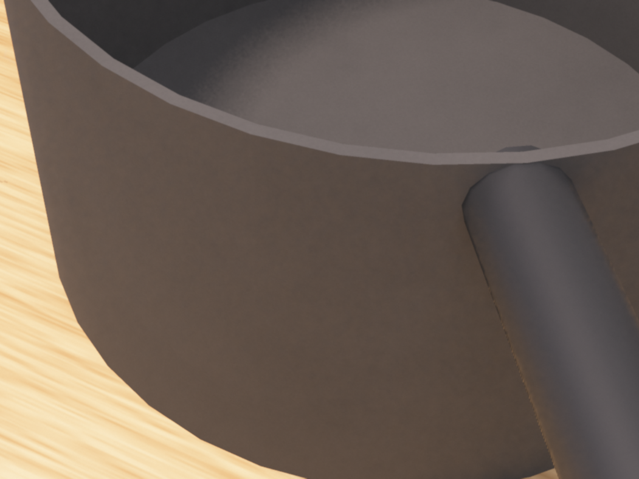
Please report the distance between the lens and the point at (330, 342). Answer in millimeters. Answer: roughly 324 mm
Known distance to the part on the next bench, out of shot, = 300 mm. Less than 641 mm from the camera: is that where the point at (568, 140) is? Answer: yes
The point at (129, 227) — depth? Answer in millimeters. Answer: roughly 329 mm
